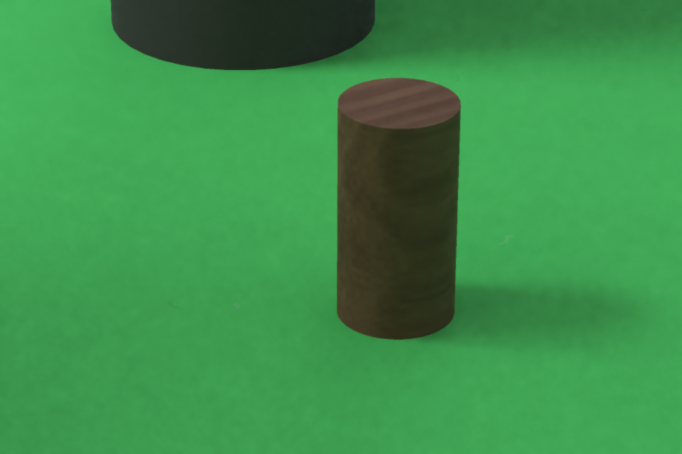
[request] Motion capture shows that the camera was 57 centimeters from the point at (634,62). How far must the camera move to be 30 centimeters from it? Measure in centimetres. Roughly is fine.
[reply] 27 centimeters
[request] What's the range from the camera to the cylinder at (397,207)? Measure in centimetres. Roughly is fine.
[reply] around 44 centimeters
